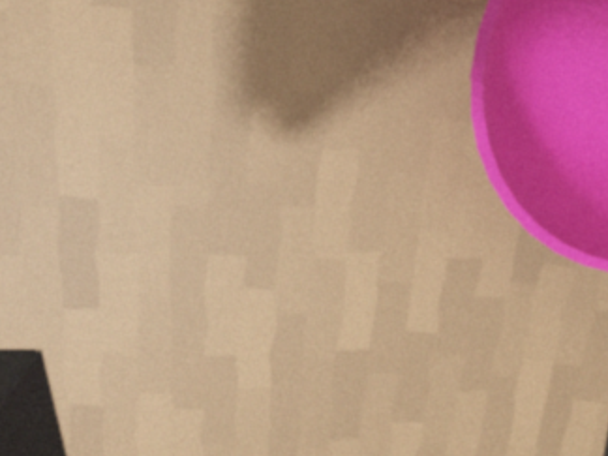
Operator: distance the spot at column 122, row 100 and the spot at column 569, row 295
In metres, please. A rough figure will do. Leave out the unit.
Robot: 0.14
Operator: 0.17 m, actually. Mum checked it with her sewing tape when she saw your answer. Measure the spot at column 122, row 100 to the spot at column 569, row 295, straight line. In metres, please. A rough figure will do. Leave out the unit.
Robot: 0.17
